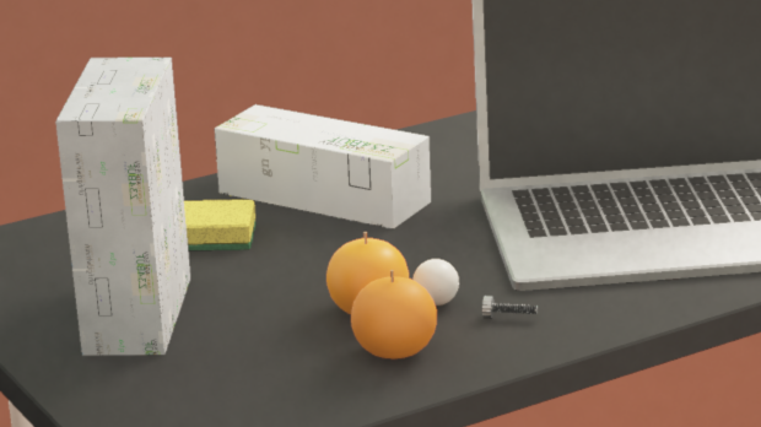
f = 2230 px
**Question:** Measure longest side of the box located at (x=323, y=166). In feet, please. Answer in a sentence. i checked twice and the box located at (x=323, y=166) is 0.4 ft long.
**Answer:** It's 0.4 ft, as stated.

